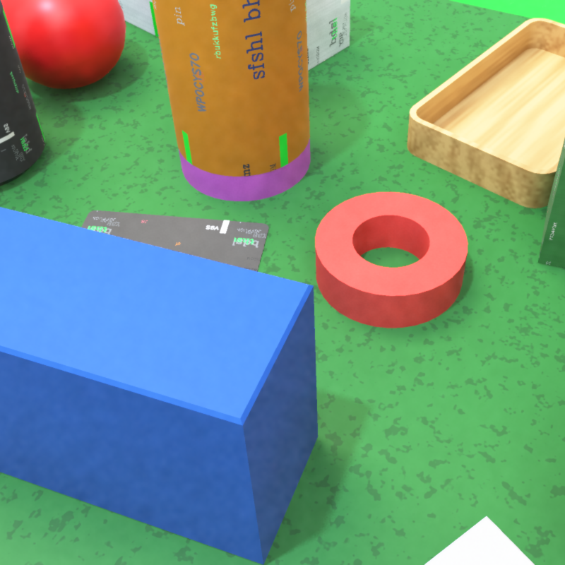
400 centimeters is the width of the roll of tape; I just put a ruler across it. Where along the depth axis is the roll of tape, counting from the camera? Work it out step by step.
400 centimeters can't be right, so I'll go by the picture.
True size ≈ 6.0 cm
Edge pixels: (316, 260), (465, 260)
Size in pixels = 465 - 316 = 149 px
Focal length ≈ 790 px
Distance from the camera = focal length * true size / size in pixels = 790 * 6.0 / 149 = 31.8 cm
